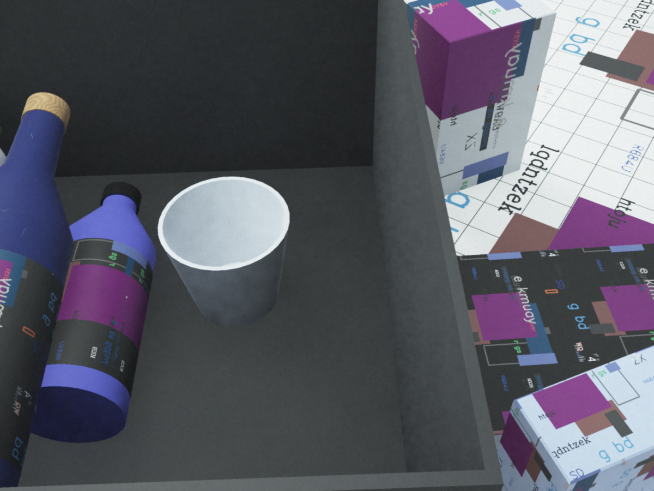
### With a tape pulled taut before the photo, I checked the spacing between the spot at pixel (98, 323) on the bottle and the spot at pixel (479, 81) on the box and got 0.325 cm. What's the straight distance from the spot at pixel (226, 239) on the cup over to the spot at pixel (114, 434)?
roughly 0.166 metres

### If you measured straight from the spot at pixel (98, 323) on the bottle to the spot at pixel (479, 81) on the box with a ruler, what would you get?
Roughly 0.325 metres. The 0.325 cm figure must have the wrong number or unit.

